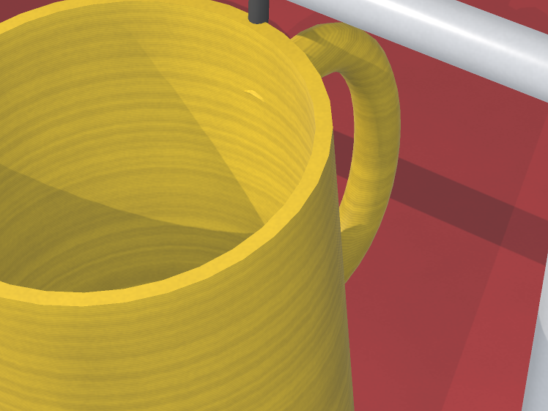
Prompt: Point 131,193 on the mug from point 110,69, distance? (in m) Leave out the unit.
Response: 0.035

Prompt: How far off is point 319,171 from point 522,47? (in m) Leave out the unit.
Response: 0.04

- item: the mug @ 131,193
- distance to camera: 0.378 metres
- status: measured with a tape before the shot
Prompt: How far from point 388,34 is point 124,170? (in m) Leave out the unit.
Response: 0.083

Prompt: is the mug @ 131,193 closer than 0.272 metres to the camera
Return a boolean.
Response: False

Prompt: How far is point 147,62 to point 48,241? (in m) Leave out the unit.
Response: 0.049

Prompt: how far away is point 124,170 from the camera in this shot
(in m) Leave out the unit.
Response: 0.373

